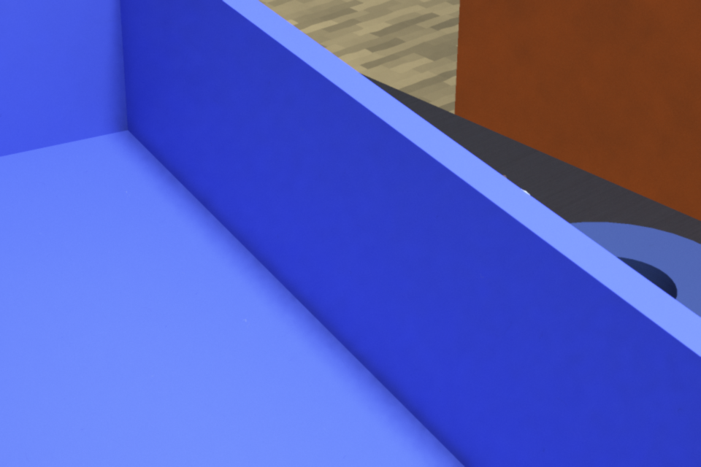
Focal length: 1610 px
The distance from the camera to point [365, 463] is 37.7cm.
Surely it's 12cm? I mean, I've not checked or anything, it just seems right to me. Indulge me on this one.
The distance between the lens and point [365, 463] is 37.7cm.
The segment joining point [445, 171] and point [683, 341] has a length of 8cm.
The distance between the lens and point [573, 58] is 84.6cm.
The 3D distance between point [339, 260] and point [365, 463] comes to 5.9cm.
